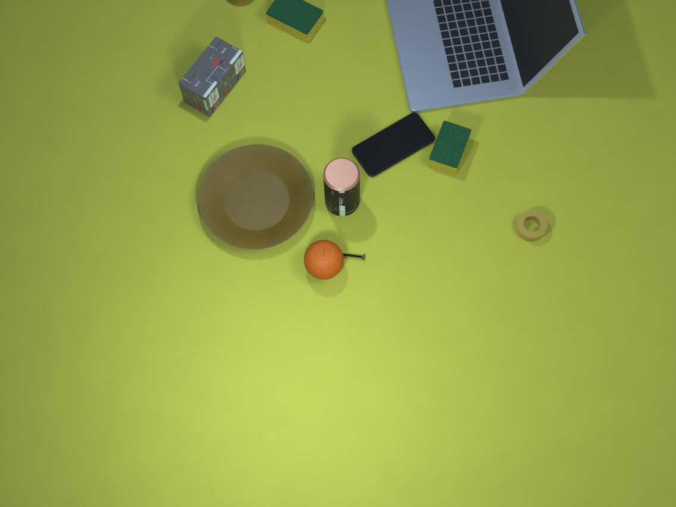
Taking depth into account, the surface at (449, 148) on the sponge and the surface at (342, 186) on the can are 0.8 ft apart.
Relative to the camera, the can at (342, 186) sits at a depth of 5.9 ft.
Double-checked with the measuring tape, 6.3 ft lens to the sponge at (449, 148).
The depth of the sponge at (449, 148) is 6.3 ft.
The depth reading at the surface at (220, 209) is 6.3 ft.
